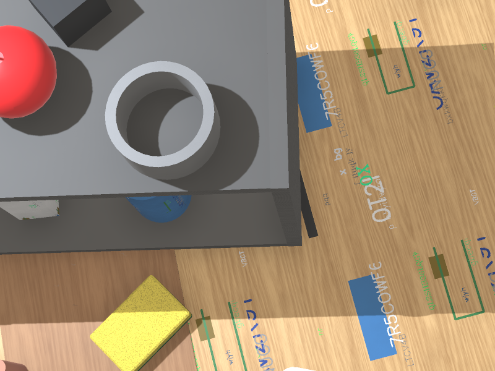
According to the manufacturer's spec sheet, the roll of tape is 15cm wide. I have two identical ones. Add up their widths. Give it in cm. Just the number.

30

